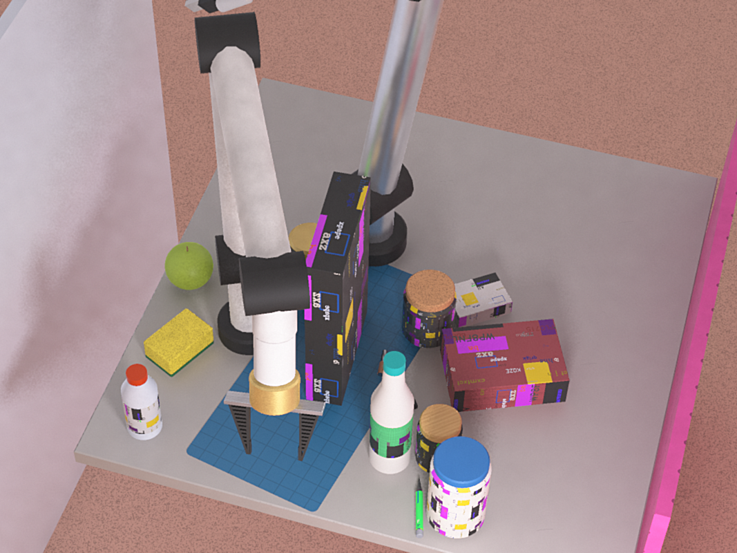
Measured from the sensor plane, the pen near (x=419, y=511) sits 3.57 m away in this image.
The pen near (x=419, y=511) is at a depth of 3.57 m.
